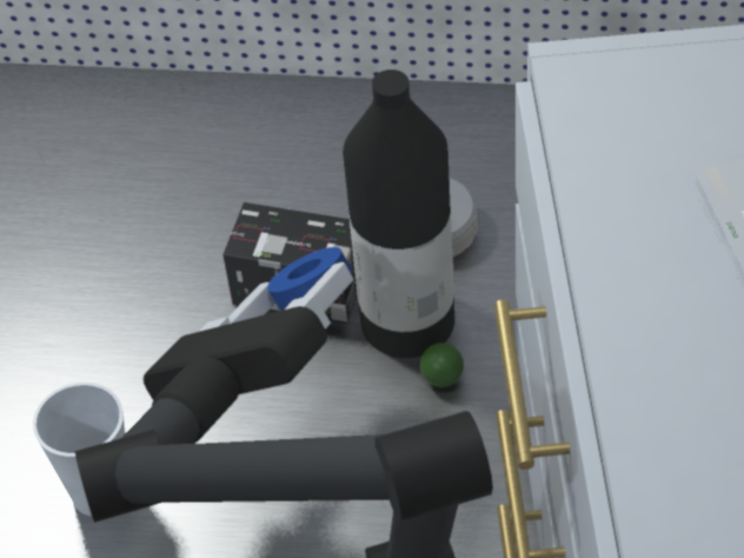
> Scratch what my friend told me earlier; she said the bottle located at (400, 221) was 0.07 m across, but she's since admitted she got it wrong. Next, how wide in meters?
0.08 m
